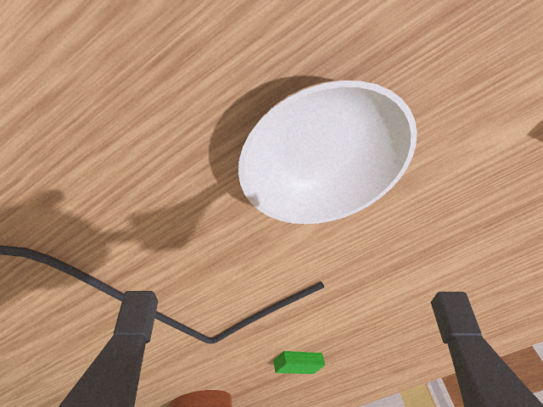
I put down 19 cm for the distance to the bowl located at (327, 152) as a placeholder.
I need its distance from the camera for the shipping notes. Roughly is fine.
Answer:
The distance from the camera to the bowl located at (327, 152) is 22 cm.
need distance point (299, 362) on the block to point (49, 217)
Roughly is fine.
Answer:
A string stretched from point (299, 362) on the block to point (49, 217) would measure 30 cm.
